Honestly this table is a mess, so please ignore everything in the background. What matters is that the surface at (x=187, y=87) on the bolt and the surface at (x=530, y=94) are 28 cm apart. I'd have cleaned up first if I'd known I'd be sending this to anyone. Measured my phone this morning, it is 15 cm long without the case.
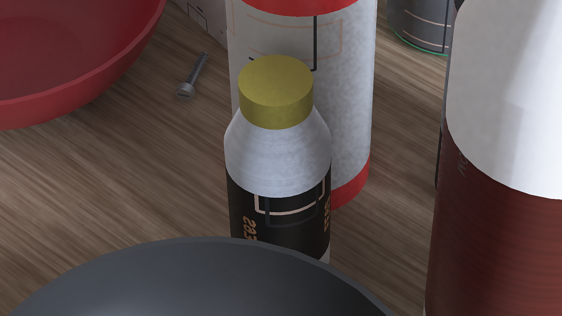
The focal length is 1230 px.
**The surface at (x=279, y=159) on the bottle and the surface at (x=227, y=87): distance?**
15.2 cm.

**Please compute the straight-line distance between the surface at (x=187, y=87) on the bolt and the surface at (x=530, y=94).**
28 cm.

